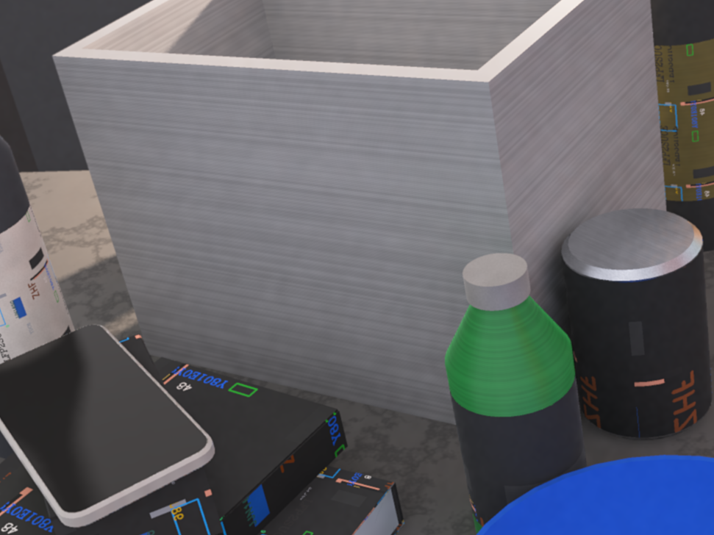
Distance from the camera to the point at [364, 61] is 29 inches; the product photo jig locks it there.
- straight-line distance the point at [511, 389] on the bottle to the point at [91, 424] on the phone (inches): 6.7
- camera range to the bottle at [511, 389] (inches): 19
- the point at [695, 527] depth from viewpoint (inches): 19.6
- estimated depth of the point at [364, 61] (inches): 29
